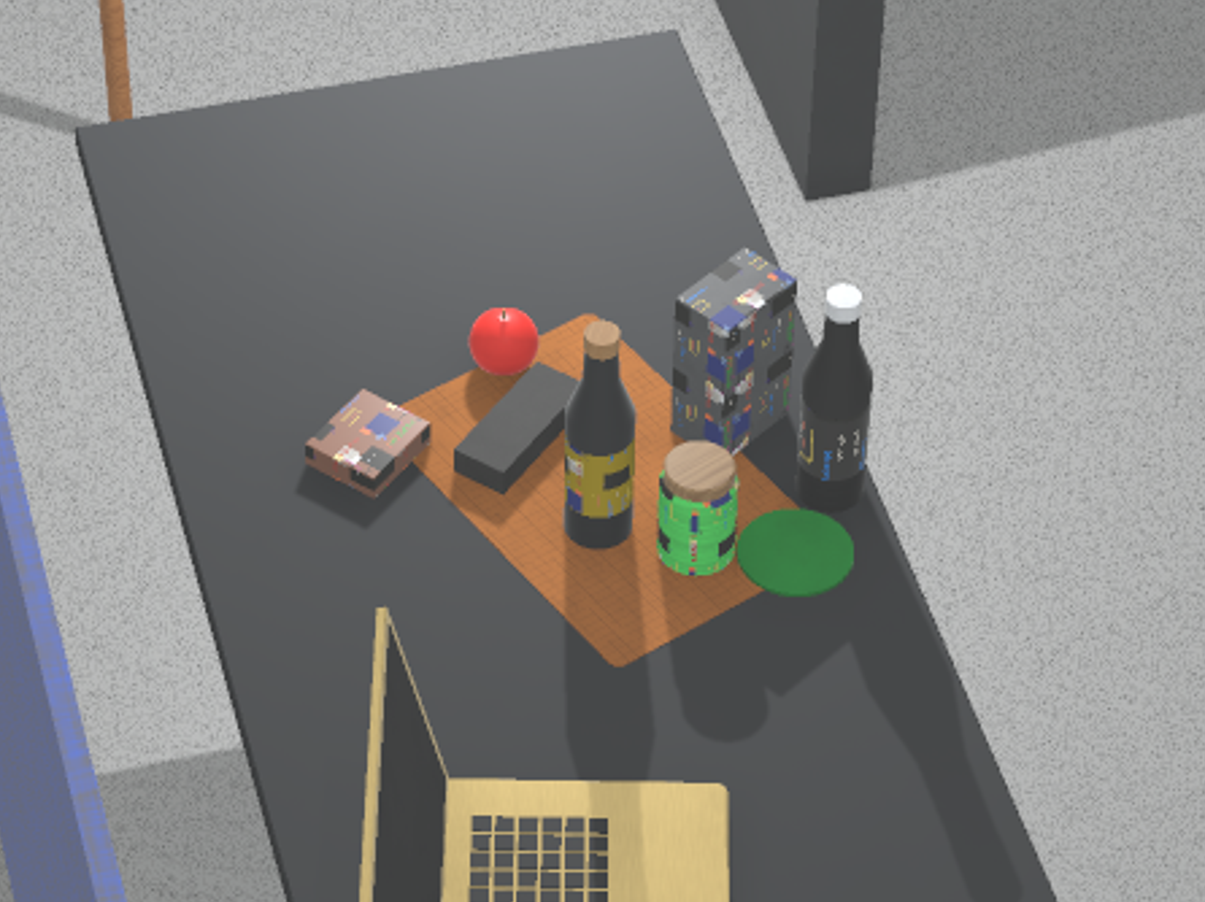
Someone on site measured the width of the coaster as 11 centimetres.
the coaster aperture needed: 11 centimetres
